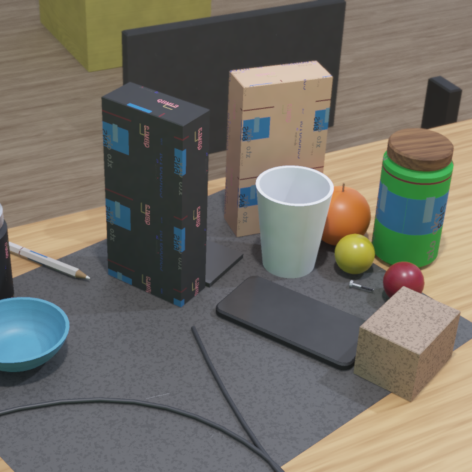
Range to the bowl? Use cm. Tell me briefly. 89.6 centimetres.
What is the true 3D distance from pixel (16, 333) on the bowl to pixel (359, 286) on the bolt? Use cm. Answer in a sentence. I get 32.6 centimetres.
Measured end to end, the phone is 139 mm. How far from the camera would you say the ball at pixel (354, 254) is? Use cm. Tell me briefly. 102.4 centimetres.
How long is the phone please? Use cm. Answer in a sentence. It's 13.9 centimetres long.
